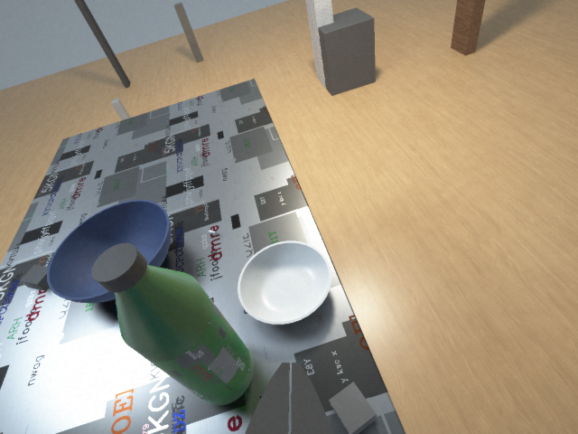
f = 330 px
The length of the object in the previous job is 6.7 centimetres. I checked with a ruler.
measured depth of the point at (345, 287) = 120.8 centimetres
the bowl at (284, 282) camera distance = 41.2 centimetres
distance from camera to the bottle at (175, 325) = 23.2 centimetres
